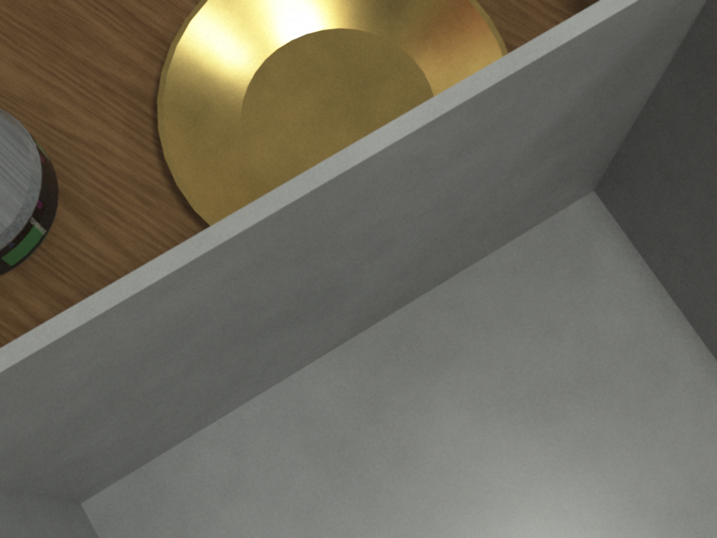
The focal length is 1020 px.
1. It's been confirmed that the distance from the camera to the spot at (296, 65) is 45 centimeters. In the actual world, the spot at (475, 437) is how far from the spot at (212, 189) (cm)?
14.7 cm.
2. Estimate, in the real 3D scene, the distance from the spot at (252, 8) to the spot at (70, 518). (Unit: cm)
22.6 cm.
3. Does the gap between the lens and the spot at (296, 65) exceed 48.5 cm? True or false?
False.
